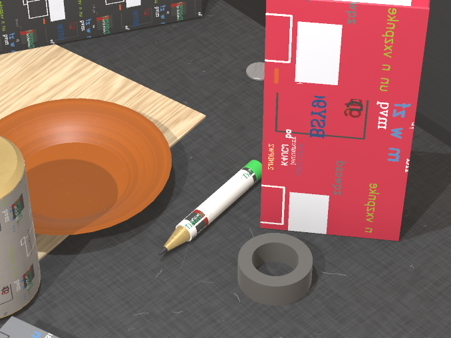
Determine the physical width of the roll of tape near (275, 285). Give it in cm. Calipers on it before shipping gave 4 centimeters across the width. 4 centimeters, going by the figure you gave.
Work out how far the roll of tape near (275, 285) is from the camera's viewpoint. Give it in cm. It's 69.7 centimeters away.
